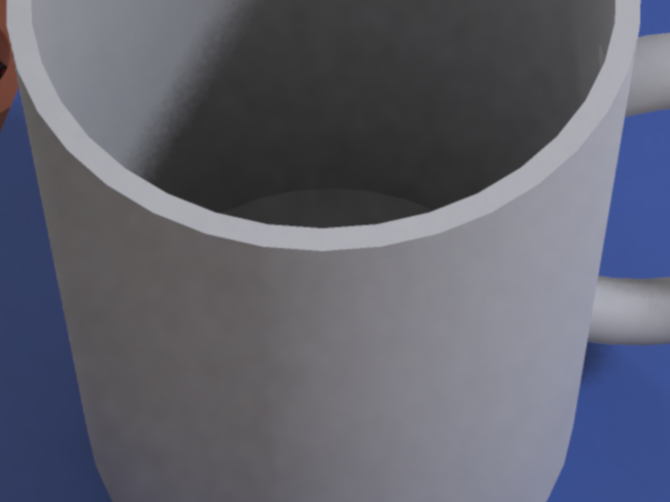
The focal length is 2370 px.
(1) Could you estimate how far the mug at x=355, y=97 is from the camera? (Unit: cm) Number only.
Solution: 36.7
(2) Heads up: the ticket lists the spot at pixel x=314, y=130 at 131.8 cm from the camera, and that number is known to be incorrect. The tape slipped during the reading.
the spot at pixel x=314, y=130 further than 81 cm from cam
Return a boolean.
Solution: False
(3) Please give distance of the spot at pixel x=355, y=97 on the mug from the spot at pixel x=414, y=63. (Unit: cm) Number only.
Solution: 1.5
